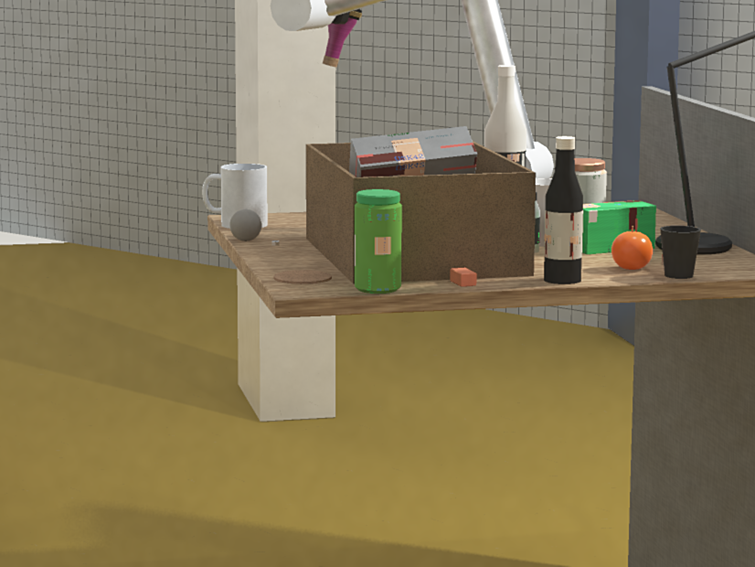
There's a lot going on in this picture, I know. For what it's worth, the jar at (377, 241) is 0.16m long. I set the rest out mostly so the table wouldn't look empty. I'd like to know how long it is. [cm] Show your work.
Physical size ~ 16.0 cm (given)
There's nothing to calculate: the length is 16.0 cm.
